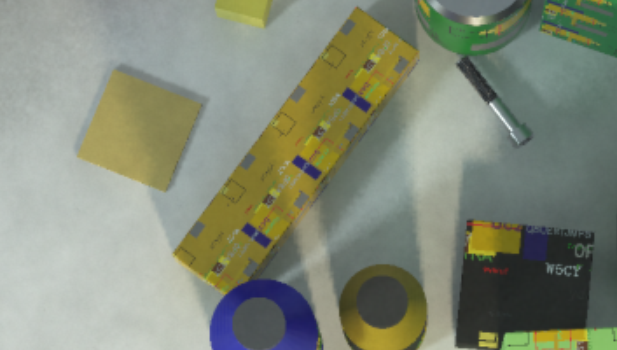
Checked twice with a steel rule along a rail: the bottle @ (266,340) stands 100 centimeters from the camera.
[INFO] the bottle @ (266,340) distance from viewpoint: 100 centimeters.
